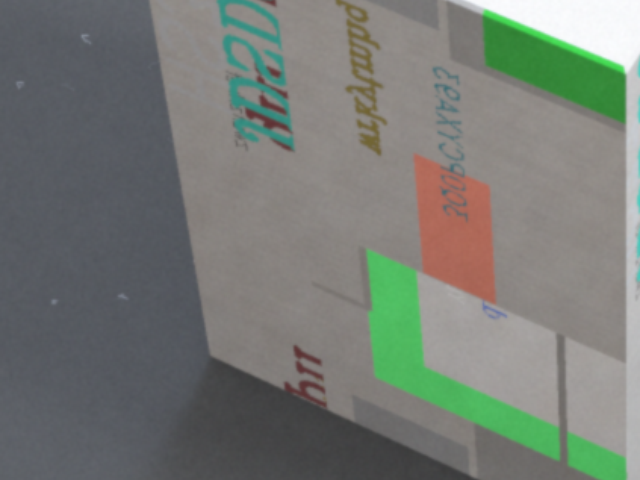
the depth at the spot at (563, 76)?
22.6 inches
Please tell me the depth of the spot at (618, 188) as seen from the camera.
23.2 inches
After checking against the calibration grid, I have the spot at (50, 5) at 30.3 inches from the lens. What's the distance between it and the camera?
30.3 inches
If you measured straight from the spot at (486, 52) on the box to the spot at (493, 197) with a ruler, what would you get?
1.6 inches
